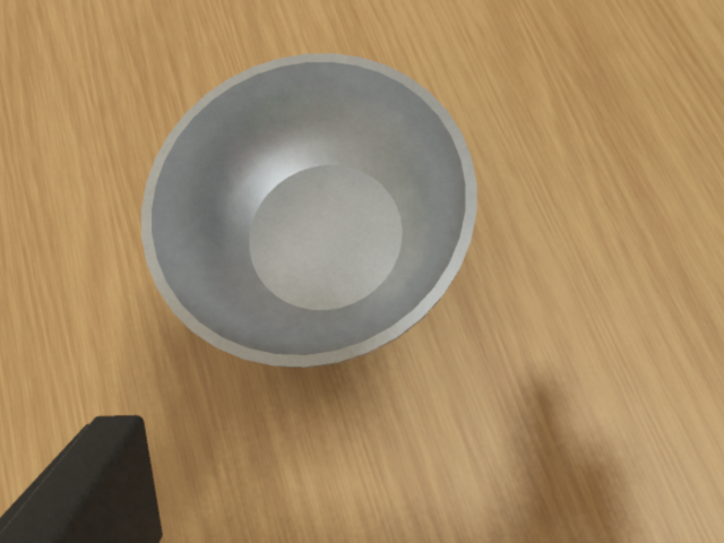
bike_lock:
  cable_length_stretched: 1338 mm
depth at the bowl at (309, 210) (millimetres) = 201
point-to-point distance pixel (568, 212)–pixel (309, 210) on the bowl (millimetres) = 83
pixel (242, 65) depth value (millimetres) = 227
